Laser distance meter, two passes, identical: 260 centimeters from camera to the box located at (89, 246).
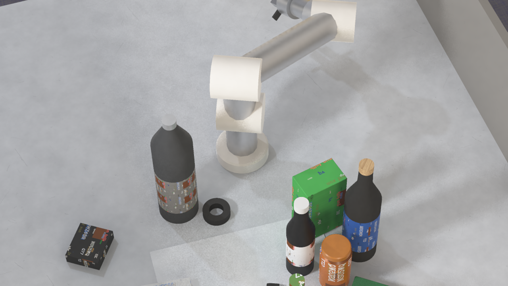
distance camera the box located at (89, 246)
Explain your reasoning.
Distance ≈ 260.0 cm, as given
Answer: 260.0 cm
